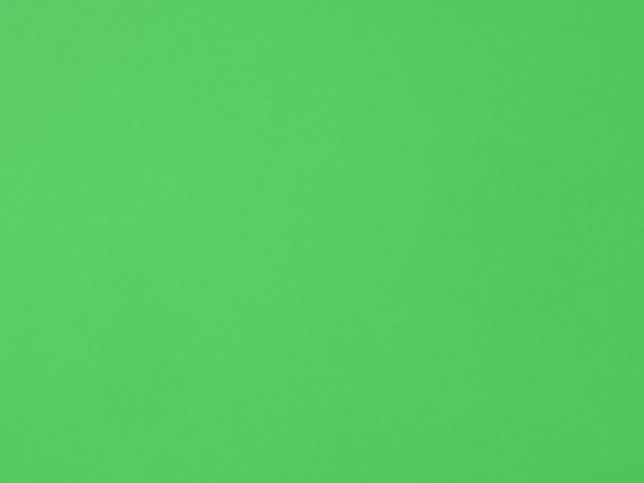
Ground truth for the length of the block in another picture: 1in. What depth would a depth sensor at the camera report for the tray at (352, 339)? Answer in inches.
4in
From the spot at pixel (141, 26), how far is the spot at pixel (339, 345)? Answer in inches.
1in
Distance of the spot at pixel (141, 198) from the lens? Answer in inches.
3in
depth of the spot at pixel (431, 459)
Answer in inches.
4in
